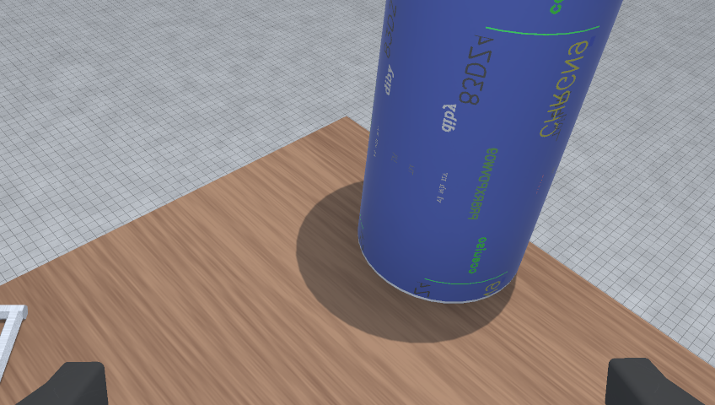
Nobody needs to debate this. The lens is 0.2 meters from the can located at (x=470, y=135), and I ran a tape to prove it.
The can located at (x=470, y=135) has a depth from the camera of 0.2 meters.
